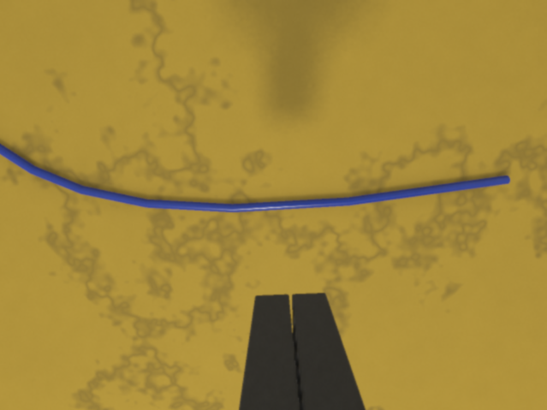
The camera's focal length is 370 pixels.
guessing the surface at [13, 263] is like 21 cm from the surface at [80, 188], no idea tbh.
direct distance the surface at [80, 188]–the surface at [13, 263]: 6.1 cm
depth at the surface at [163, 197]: 18.6 cm
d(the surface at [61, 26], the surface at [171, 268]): 12.3 cm
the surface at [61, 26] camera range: 16.3 cm
